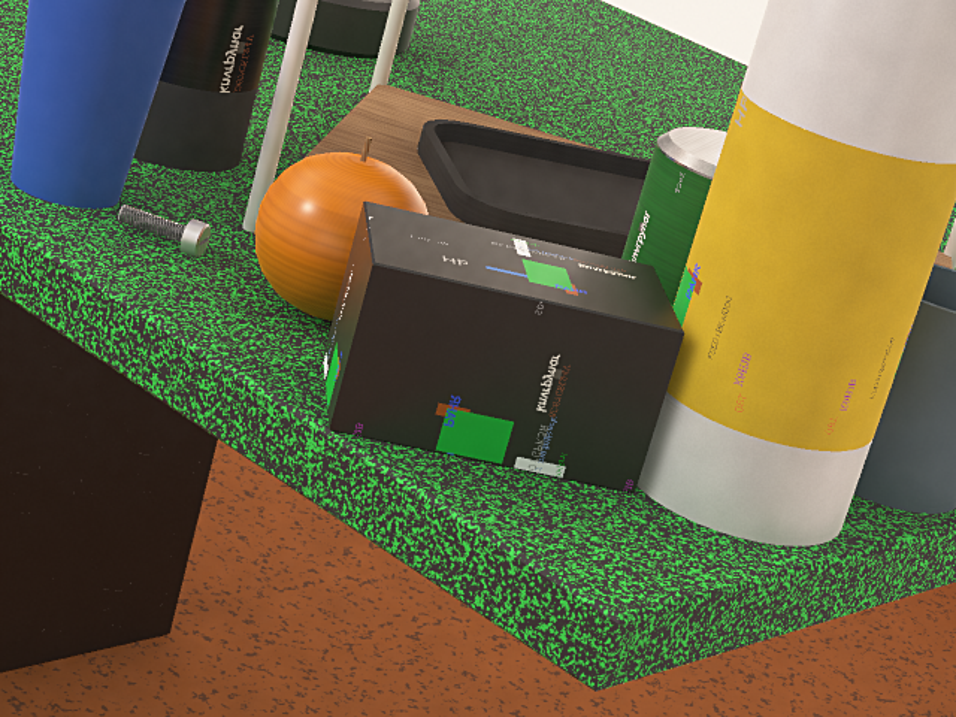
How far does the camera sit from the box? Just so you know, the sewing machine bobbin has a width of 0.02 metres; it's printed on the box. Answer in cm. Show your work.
True size ≈ 13.3 cm
Edge pixels: (334, 312), (666, 387)
Size in the image = √((666 - 334)² + (387 - 312)²) = 340 px
Focal length ≈ 2450 px
Depth = focal length · true size / size in the image = 2450 · 13.3 / 340 = 95.8 cm
